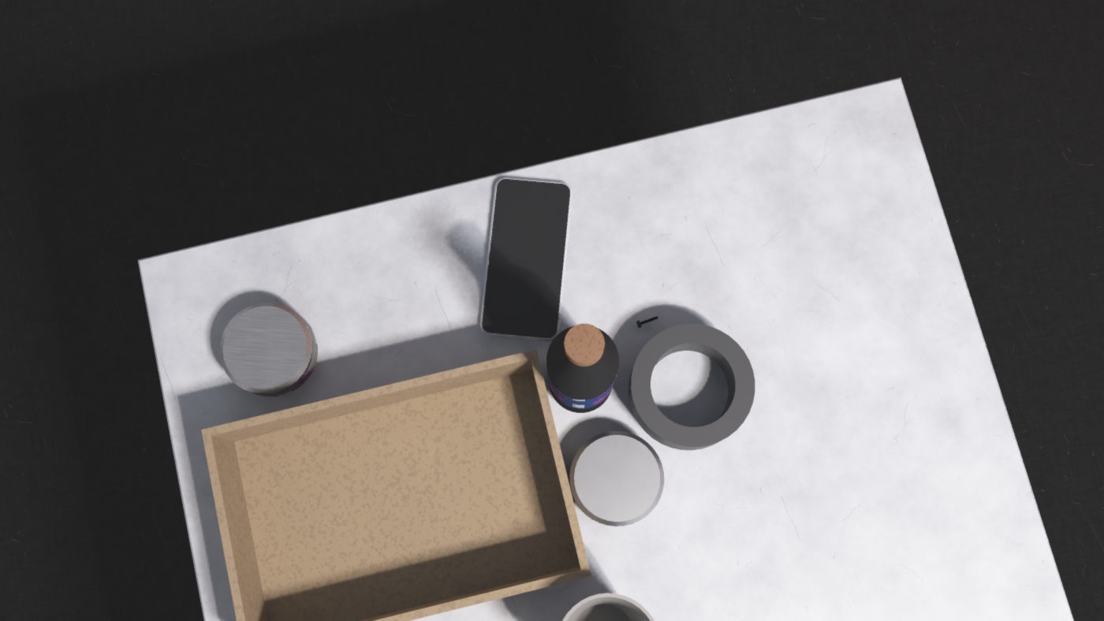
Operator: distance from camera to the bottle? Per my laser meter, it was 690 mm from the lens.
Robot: 690 mm
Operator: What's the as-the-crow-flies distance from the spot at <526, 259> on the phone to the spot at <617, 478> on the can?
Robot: 176 mm
